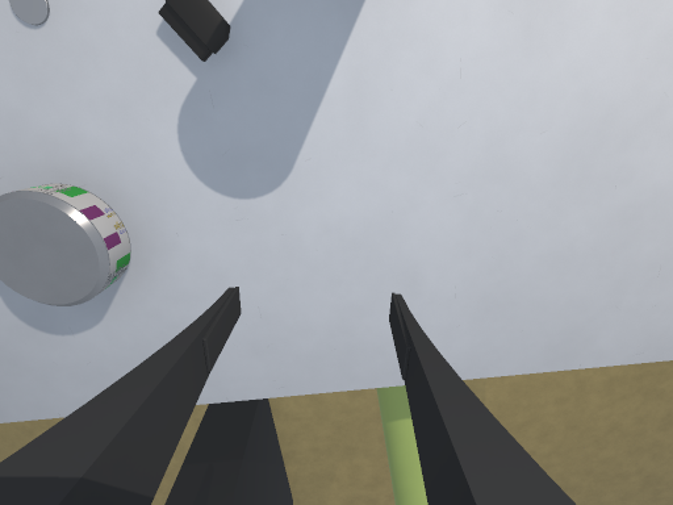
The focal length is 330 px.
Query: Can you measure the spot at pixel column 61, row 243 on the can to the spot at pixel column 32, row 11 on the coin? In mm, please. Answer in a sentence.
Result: The Euclidean distance from the spot at pixel column 61, row 243 on the can to the spot at pixel column 32, row 11 on the coin measures 142 mm.
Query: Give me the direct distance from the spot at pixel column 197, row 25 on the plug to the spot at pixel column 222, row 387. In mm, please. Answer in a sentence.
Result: As the crow flies, the spot at pixel column 197, row 25 on the plug to the spot at pixel column 222, row 387 is 286 mm.
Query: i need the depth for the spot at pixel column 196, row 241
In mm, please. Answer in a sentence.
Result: Along the camera's viewing axis, the spot at pixel column 196, row 241 is 258 mm out.
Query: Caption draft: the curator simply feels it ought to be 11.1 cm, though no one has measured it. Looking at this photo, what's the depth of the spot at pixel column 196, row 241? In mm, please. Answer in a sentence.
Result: The spot at pixel column 196, row 241 has a depth from the camera of 258 mm.
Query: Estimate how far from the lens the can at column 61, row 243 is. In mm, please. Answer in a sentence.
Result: The z-distance from the camera to the can at column 61, row 243 is 221 mm.
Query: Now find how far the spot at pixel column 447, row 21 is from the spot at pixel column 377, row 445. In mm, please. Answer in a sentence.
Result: The 3D distance between the spot at pixel column 377, row 445 and the spot at pixel column 447, row 21 comes to 1404 mm.
